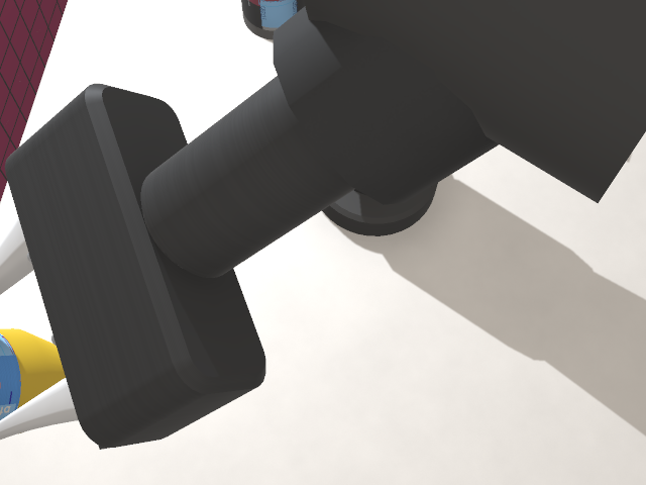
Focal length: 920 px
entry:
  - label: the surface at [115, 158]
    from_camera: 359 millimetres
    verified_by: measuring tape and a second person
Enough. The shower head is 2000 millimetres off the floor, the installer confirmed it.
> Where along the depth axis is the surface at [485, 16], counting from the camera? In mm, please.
252 millimetres.
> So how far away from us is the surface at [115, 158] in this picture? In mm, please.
359 millimetres.
